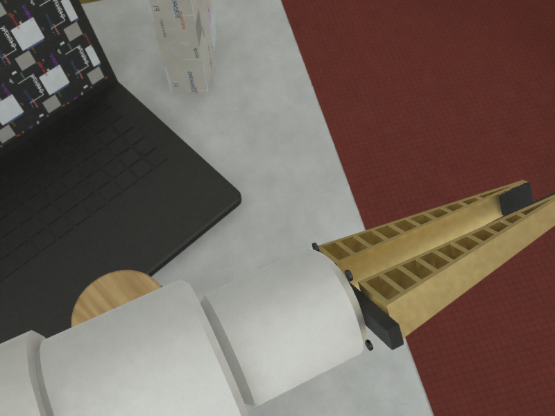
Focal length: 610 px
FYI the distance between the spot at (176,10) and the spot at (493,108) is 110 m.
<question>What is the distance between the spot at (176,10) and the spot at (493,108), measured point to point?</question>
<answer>Roughly 110.7 cm. The 110 m figure must have the wrong number or unit.</answer>
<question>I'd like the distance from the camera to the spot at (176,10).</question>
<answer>Approximately 56.7 cm.</answer>
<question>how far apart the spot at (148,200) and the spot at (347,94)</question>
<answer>Approximately 101.3 cm.</answer>
